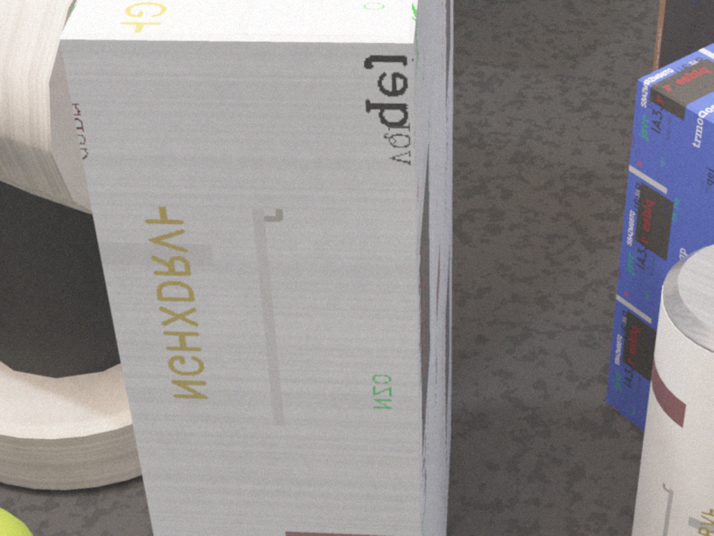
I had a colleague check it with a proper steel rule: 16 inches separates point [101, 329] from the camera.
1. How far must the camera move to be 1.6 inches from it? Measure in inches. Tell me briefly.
That comes to 14.4 inches.
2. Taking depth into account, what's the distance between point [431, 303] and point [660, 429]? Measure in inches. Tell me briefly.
Straight line: 4.1 inches.
